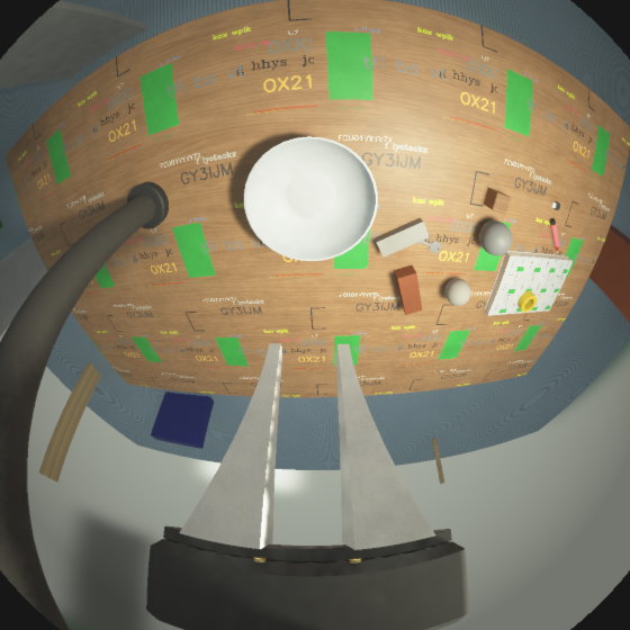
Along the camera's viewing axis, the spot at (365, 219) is 36 cm out.
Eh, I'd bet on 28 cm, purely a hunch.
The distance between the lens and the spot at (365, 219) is 36 cm.
